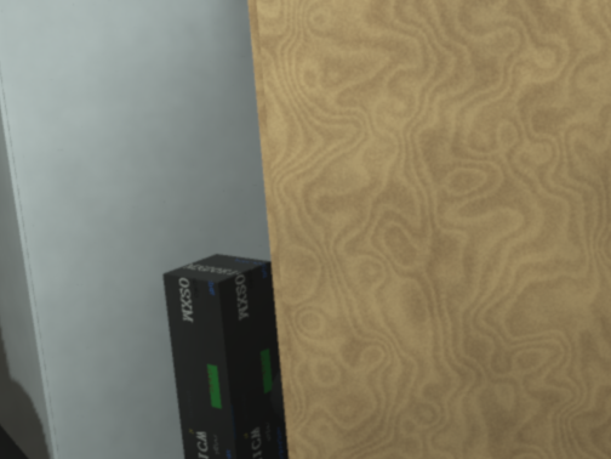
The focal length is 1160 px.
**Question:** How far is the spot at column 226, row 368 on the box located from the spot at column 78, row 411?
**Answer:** 15.1 cm

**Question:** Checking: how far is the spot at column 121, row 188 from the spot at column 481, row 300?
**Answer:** 64.9 cm

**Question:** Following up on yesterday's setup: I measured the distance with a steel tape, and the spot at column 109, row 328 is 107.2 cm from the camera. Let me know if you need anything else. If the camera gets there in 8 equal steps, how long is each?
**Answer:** 13.4 cm

